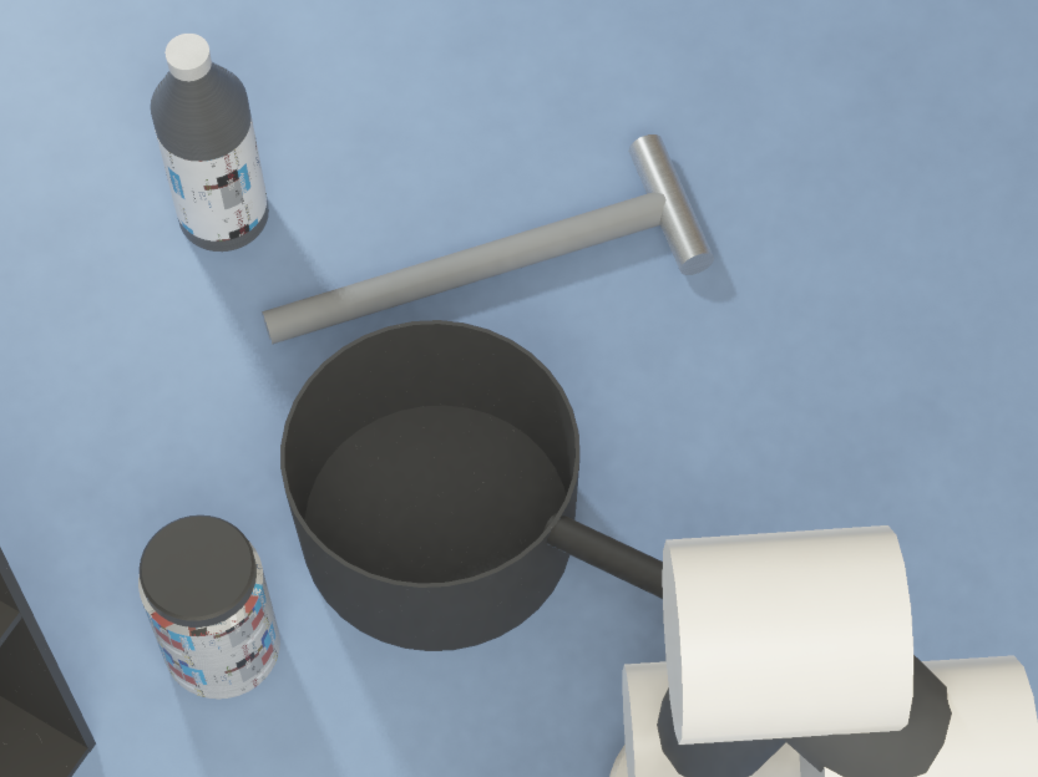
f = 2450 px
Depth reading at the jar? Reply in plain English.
The z-distance from the camera to the jar is 1.57 m.
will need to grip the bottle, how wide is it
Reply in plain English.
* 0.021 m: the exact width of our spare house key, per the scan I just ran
Width-wise, the bottle comes in at 0.07 m.
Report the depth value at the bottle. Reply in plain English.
The camera sees the bottle at a depth of 1.71 m.
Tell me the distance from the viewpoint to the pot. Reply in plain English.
Seen from the camera, the pot lies at a depth of 1.74 m.
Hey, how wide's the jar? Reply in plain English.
Measured across, the jar comes to 0.08 m.
